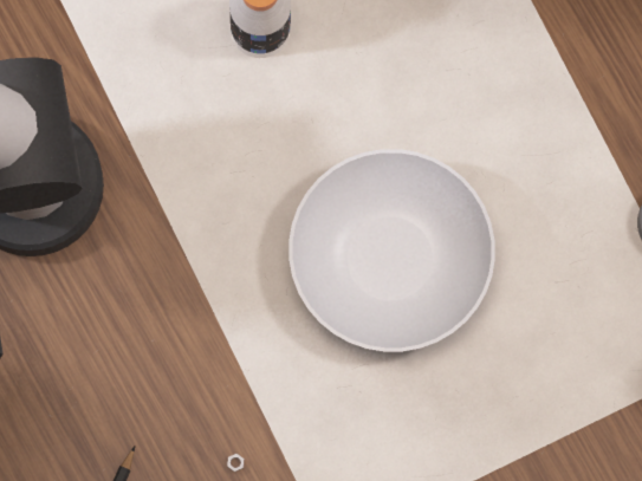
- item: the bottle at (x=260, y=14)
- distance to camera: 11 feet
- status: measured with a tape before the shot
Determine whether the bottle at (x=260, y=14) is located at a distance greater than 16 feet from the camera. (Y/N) N
